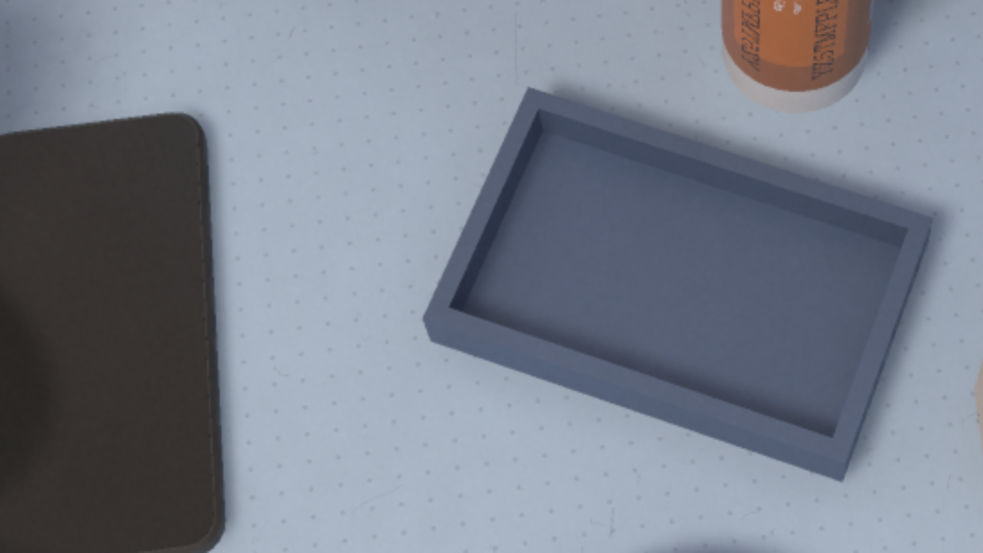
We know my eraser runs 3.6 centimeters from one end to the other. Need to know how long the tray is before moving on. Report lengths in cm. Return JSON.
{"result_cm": 13.6}

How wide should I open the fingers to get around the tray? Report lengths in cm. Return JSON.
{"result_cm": 8.8}

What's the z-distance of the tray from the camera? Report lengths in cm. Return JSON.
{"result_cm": 66}

